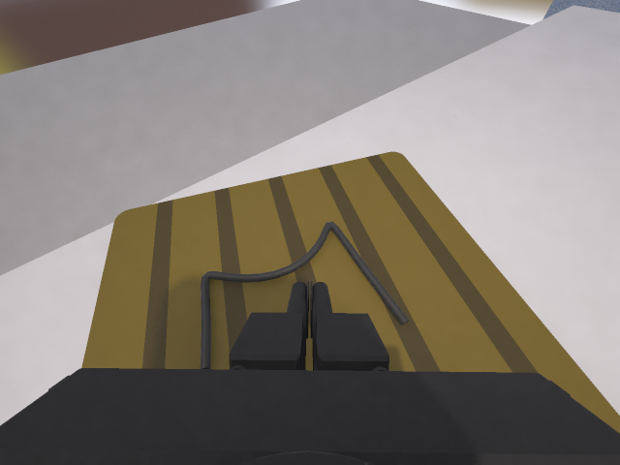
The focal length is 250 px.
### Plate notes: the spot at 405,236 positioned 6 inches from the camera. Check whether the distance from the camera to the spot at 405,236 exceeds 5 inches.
Yes

